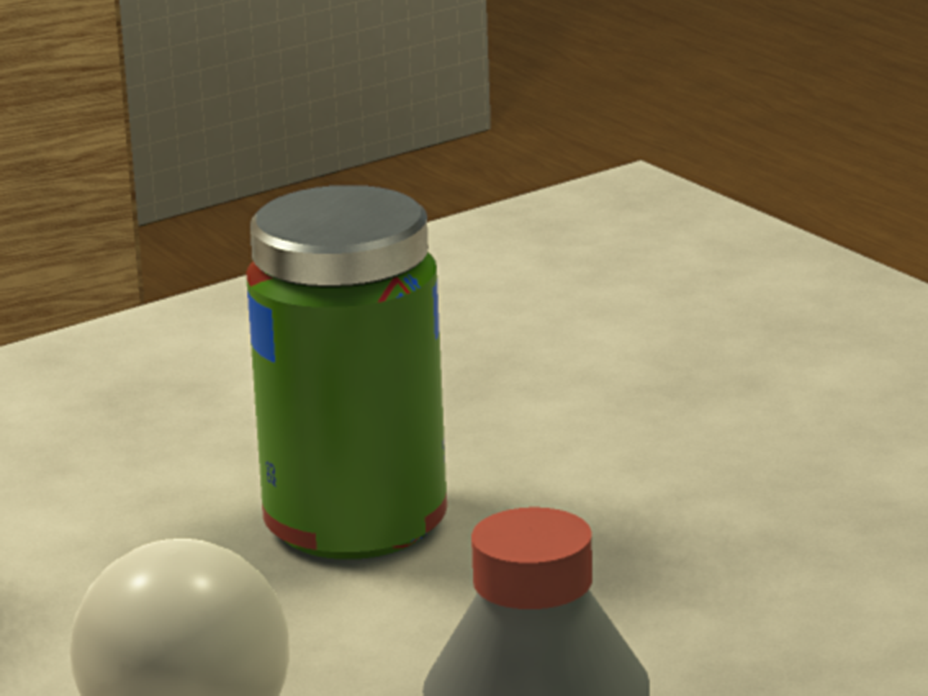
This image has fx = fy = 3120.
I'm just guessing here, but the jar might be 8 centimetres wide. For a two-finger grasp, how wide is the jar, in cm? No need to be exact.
6
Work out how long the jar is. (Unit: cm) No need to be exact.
13
